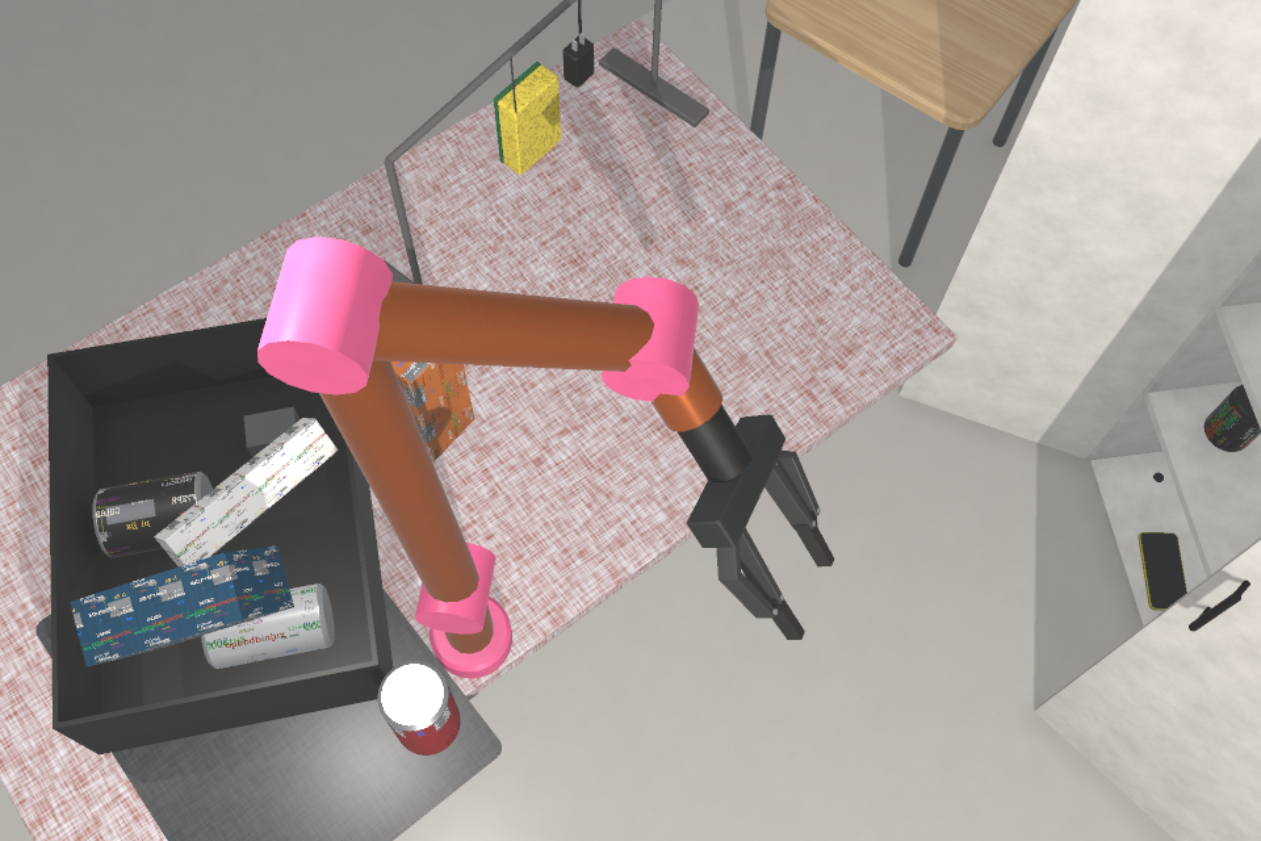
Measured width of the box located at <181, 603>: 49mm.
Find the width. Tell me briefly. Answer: Based on your figure, 49mm.
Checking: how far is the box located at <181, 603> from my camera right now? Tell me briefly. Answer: 881mm.
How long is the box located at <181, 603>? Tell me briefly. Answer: It's 145mm long.
